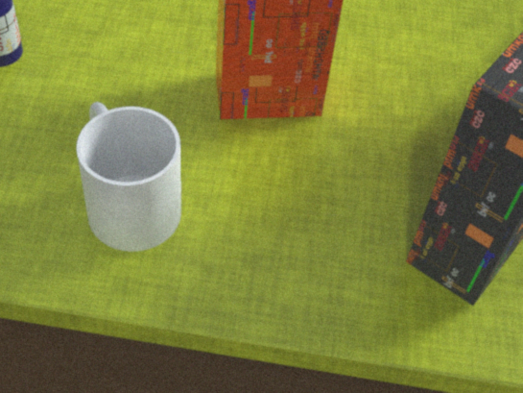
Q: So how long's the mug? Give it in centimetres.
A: Around 11.6 centimetres
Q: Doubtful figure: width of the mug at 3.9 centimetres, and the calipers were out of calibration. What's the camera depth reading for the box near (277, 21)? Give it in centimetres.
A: Around 66.9 centimetres
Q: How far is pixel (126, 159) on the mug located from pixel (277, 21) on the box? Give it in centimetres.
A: Around 17 centimetres
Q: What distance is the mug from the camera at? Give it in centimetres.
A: Around 69 centimetres
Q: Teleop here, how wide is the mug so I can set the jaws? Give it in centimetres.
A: Around 7.4 centimetres
